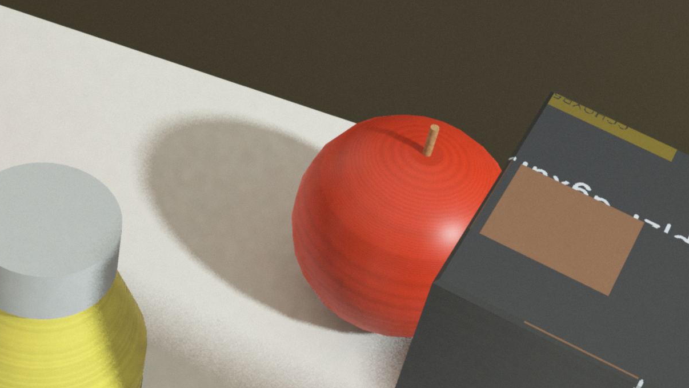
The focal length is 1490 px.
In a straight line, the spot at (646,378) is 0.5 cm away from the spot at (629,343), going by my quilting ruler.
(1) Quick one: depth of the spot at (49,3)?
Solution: 62.5 cm.
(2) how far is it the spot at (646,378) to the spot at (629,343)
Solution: 0.5 cm
